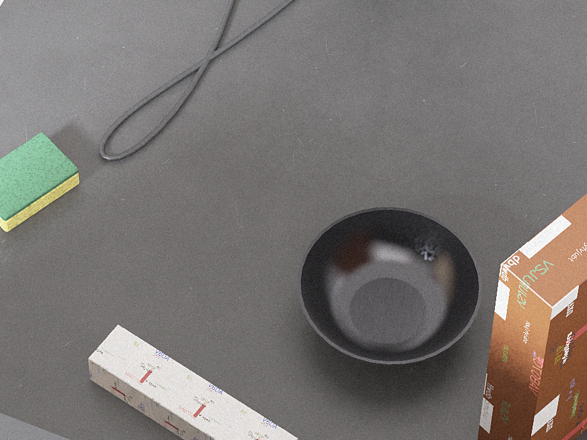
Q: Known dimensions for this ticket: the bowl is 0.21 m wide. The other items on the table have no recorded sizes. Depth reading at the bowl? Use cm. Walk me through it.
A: Real span = 21.0 cm (given)
Endpoints: (298, 276), (481, 296)
Span in pixels = √((481 - 298)² + (296 - 276)²) = 184 px
Focal length ≈ 2820 px
Distance = focal length · real span / span in pixels = 2820 · 21.0 / 184 = 321.8 cm
